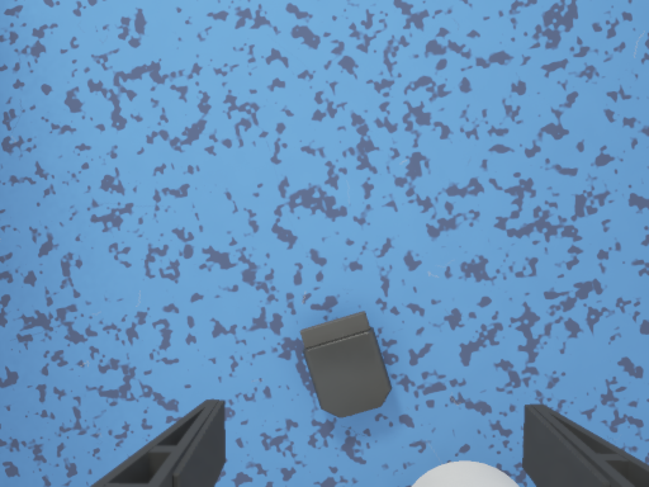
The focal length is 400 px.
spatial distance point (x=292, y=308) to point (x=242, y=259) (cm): 3
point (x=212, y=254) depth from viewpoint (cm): 17
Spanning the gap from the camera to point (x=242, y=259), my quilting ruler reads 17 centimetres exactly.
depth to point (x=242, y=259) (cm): 17
